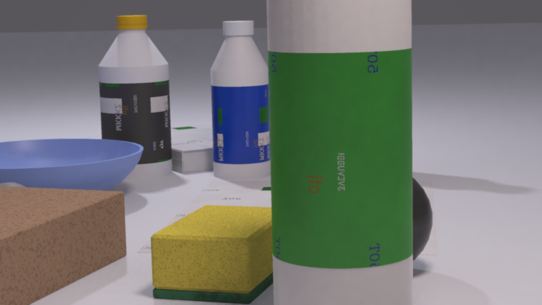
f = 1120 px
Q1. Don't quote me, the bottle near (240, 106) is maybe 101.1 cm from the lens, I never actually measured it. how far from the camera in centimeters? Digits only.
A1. 108

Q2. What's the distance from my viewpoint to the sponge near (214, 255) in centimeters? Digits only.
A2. 65.7

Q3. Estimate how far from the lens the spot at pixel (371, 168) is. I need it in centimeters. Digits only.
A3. 56.8

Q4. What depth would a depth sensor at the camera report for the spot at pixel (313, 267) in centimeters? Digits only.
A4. 57.8

